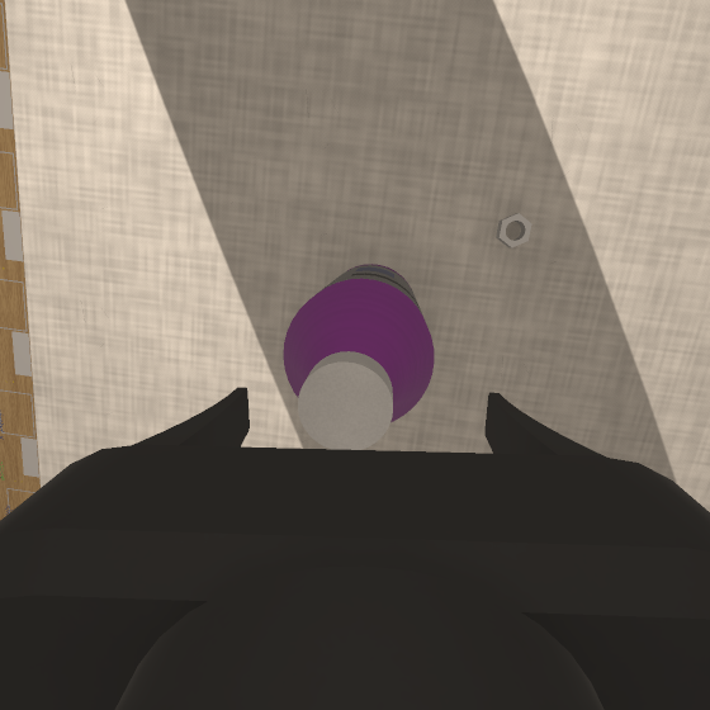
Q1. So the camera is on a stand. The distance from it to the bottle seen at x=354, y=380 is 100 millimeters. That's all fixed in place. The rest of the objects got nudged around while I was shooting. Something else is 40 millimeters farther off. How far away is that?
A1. 140 millimeters

